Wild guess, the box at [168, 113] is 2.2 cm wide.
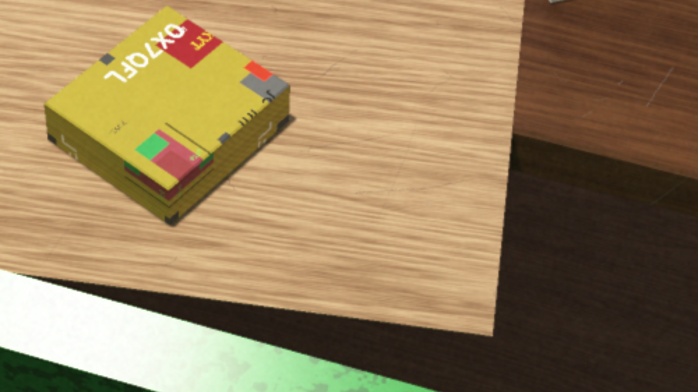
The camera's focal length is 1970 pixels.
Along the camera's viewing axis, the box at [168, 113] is 86.3 cm out.
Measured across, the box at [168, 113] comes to 8.4 cm.
